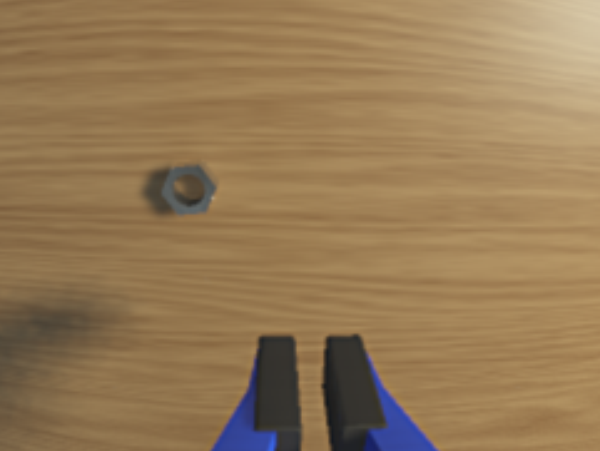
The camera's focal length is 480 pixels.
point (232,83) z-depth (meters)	0.18
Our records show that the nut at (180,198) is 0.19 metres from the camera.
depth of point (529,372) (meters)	0.24
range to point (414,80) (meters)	0.18
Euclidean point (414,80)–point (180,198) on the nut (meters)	0.11
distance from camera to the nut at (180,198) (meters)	0.19
